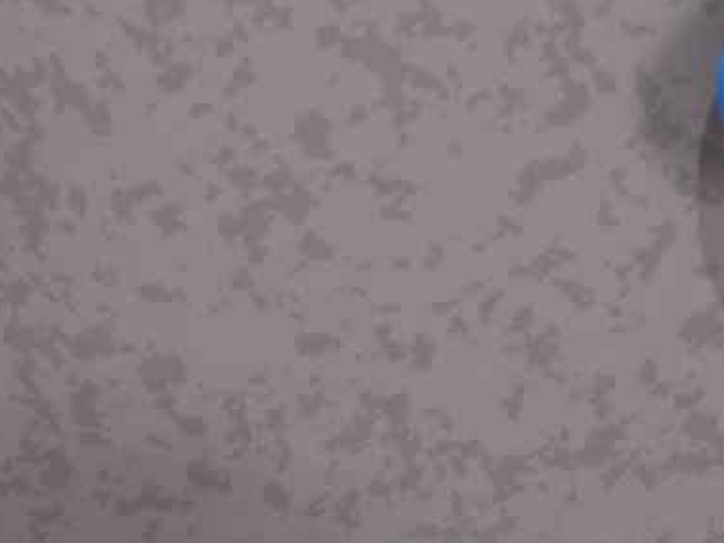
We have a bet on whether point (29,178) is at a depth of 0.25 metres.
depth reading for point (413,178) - 0.195 metres
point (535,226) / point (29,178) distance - 0.107 metres
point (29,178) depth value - 0.189 metres
